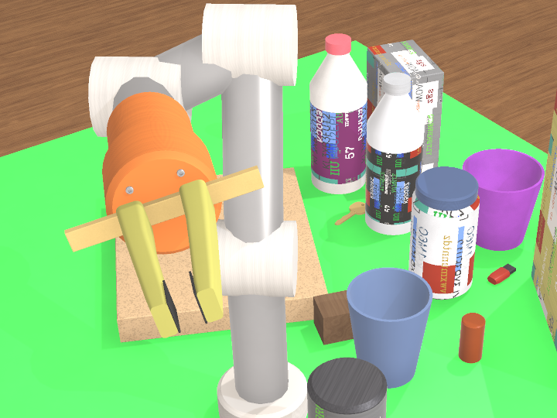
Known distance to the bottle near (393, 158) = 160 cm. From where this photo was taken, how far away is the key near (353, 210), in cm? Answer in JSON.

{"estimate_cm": 173.4}

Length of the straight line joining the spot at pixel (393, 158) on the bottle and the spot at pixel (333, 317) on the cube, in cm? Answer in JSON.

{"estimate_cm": 28.9}

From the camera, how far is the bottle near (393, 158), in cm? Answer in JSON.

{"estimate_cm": 160}

